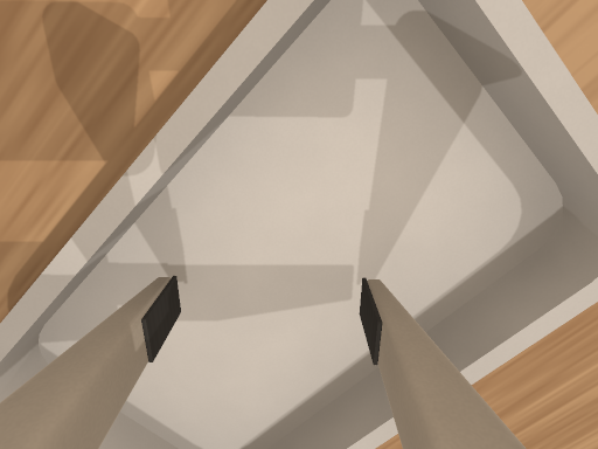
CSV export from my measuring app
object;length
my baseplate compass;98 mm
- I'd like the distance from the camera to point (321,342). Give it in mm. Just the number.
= 140
